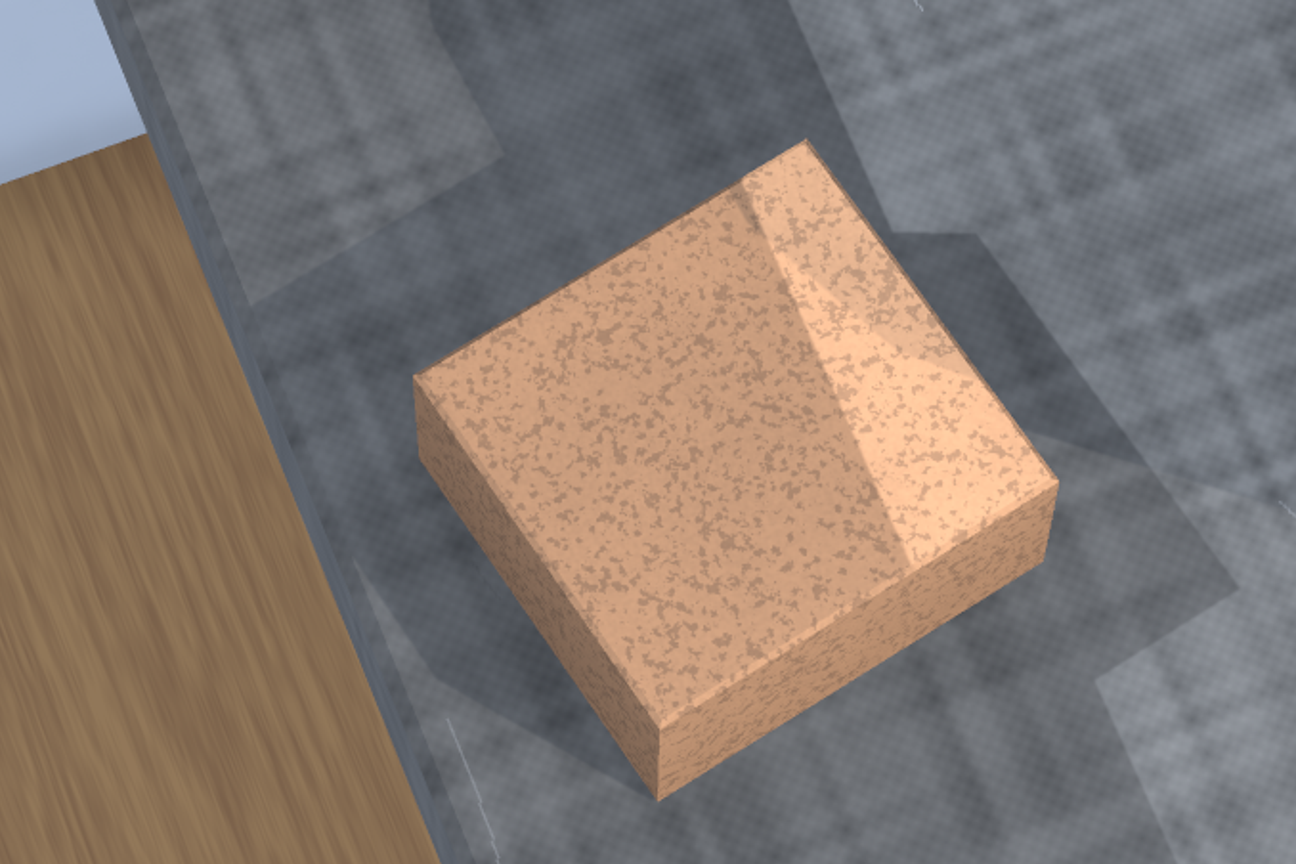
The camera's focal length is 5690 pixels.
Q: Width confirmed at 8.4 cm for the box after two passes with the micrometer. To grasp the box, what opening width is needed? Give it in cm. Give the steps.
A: Actual size = 8.4 cm (from the question)
So the width is 8.4 cm.
